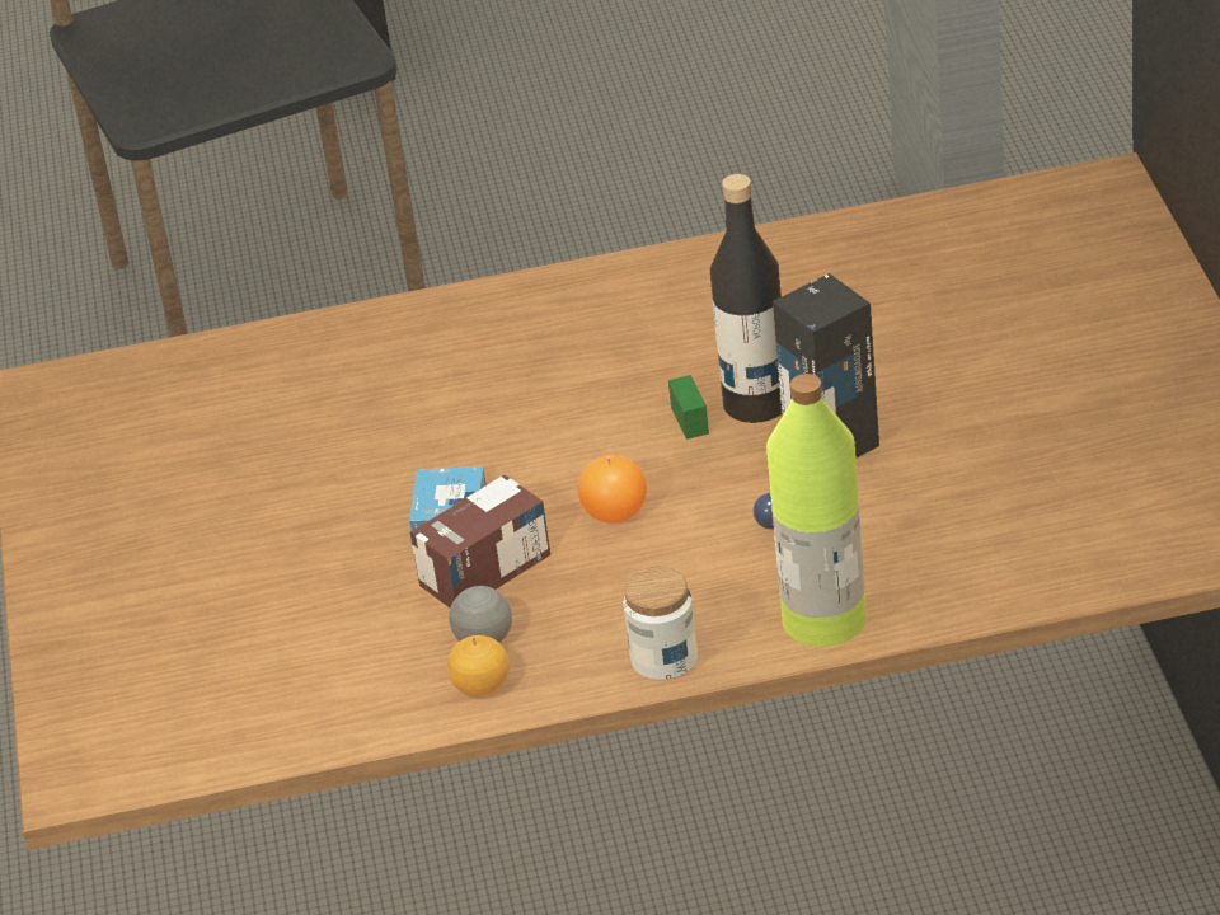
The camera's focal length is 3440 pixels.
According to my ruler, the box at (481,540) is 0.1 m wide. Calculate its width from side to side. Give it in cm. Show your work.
Real span ≈ 10.0 cm (given)
Answer: 10.0 cm
